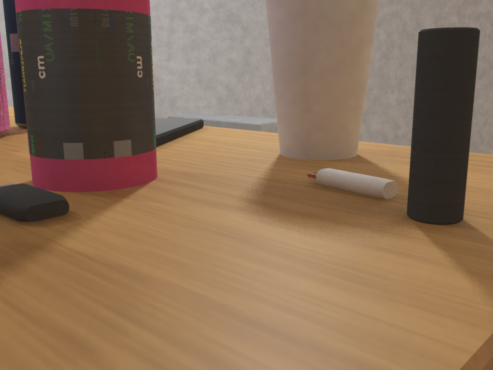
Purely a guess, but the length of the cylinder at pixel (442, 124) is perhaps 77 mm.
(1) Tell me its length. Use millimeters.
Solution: 66 mm.
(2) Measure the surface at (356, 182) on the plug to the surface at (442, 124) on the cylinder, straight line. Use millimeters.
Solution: 58 mm.
